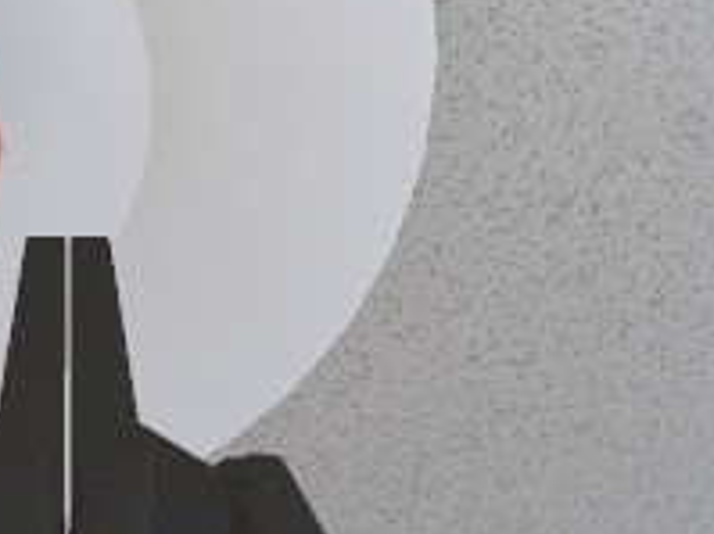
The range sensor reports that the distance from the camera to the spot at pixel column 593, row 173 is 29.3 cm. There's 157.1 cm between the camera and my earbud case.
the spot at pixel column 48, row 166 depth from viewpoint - 23.3 cm
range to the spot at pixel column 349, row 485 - 36.4 cm
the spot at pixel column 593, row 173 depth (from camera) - 29.3 cm
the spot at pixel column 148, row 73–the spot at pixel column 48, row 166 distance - 4.1 cm
